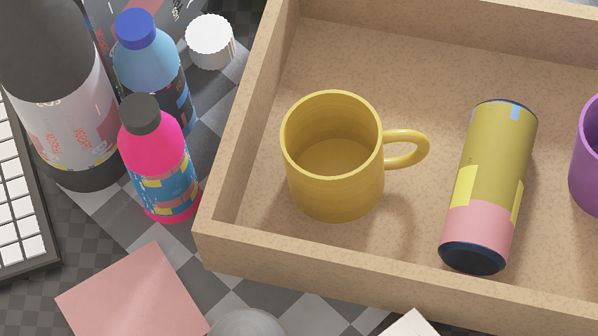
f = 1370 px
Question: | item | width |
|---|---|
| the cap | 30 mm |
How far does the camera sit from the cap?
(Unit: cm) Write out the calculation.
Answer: Real size: about 3.0 cm (given)
Opposite edges: (187, 47), (233, 36)
Apparent size = sqrt((233 - 187)^2 + (47 - 36)^2) = 47 px
Depth = focal length * real size / apparent size = 1370 * 3.0 / 47 = 87.4 cm
